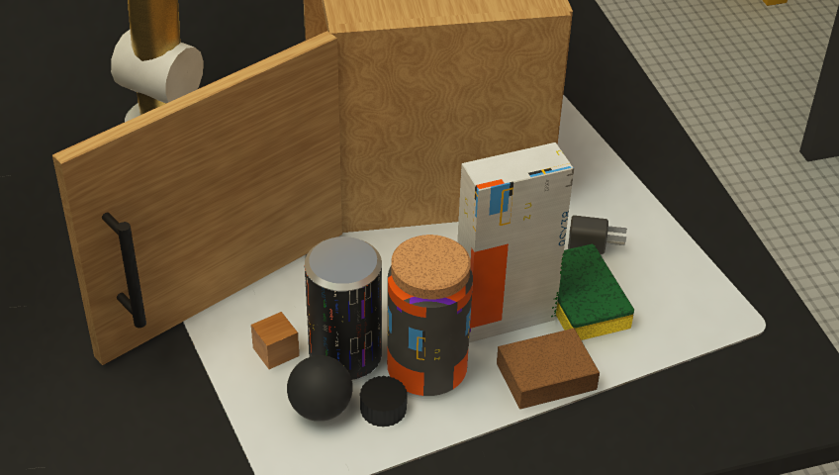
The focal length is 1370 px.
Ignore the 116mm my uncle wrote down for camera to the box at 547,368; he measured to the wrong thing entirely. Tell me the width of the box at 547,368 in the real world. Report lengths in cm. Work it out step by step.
Depth ≈ 121.9 cm
Edges: (504, 379), (590, 357)
Span in pixels = sqrt((590 - 504)^2 + (379 - 357)^2) = 89 px
True span = depth * span in pixels / focal length = 121.9 * 89 / 1370 = 7.9 cm
